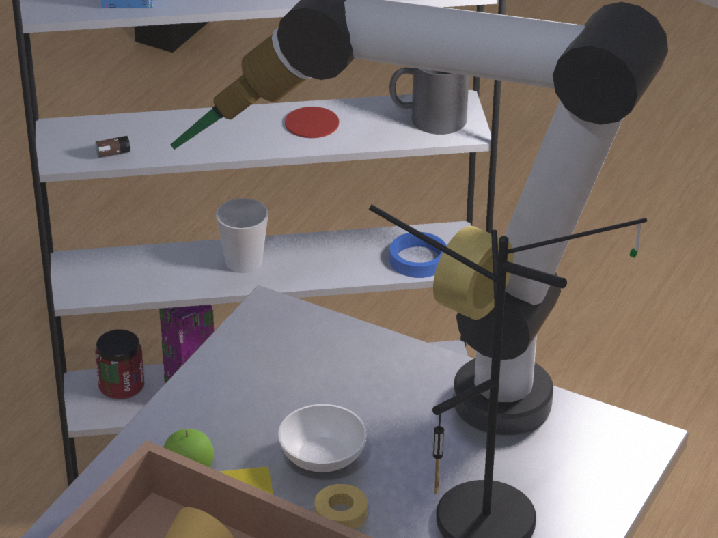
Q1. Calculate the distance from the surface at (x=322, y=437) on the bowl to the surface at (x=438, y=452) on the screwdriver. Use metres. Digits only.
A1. 0.35

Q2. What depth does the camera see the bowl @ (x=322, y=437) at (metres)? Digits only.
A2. 2.57

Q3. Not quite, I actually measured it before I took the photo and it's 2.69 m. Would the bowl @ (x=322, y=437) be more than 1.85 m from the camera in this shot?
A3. Yes

